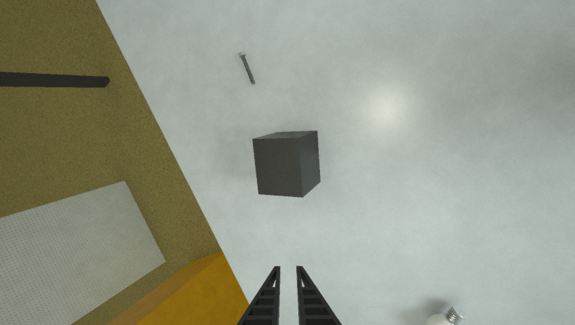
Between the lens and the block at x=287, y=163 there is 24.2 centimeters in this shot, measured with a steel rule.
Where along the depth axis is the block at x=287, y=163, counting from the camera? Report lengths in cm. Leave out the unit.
24.2

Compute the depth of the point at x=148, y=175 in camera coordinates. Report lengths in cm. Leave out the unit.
160.7

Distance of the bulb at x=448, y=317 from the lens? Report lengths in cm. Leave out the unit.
24.6

